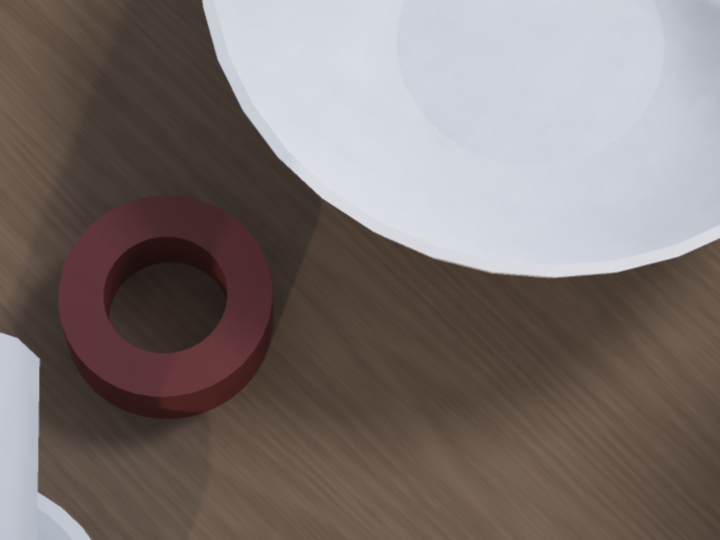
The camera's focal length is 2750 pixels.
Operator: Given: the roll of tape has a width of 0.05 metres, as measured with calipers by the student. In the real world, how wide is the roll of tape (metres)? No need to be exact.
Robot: 0.05 metres
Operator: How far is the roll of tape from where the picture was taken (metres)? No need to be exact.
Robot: 0.66 metres
